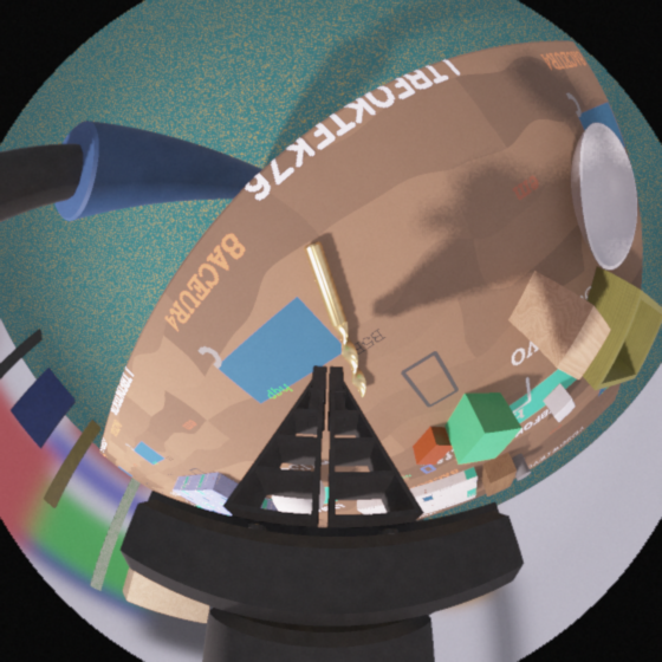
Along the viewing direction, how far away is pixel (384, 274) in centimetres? 14.2 centimeters
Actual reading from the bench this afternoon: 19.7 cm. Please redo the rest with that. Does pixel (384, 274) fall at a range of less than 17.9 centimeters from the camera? no
